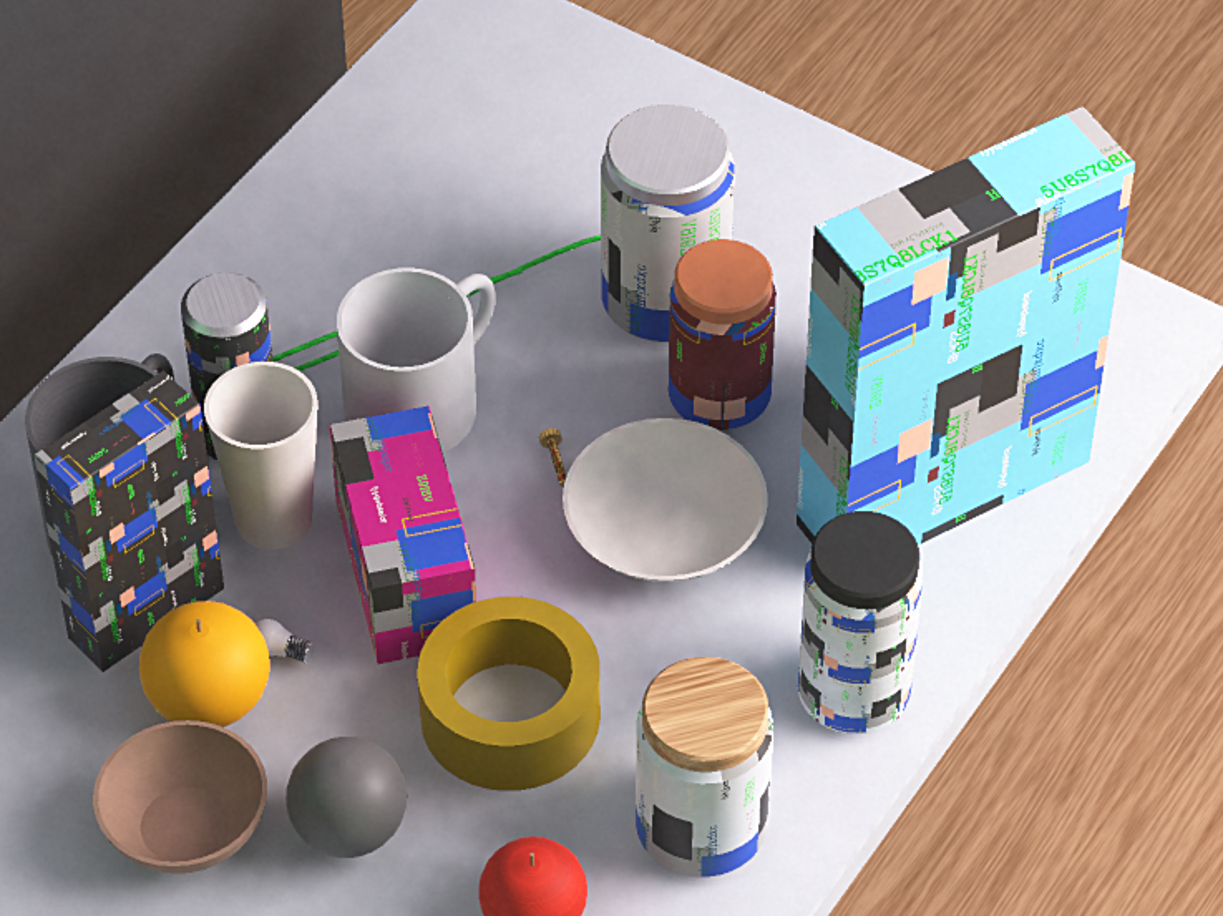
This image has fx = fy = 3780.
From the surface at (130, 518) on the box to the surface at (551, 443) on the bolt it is 1ft.
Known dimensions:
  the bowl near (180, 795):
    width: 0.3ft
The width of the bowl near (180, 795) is 0.3ft.
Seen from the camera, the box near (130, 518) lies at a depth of 7ft.
